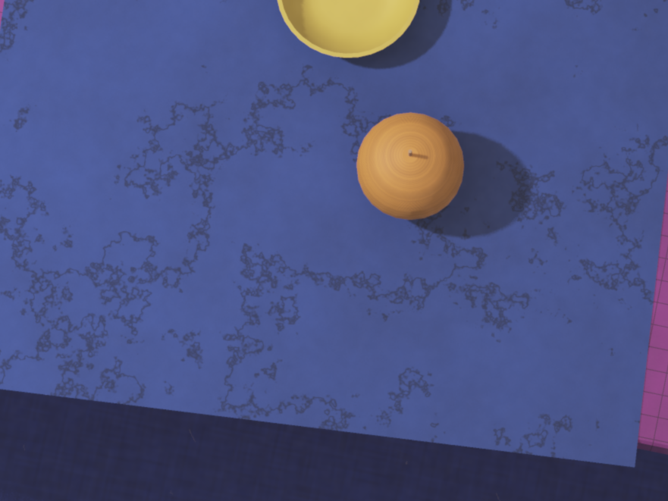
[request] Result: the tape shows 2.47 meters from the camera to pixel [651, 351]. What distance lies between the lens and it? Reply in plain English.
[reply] It's 2.47 meters, as stated.
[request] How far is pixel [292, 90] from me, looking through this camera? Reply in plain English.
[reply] 2.51 meters.
